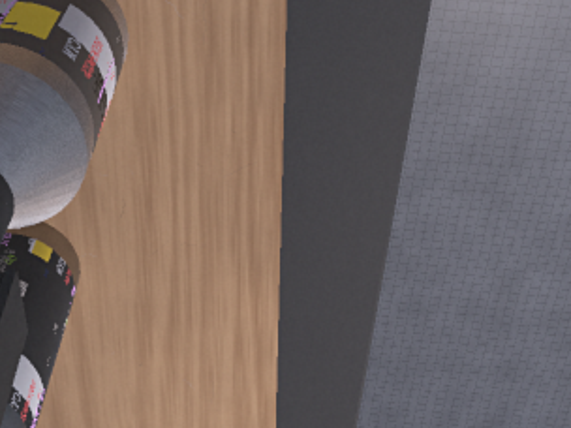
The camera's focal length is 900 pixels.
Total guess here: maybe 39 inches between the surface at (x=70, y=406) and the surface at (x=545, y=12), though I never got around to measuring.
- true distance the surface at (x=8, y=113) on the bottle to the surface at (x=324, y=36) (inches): 6
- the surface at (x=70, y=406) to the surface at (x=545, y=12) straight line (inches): 37.3
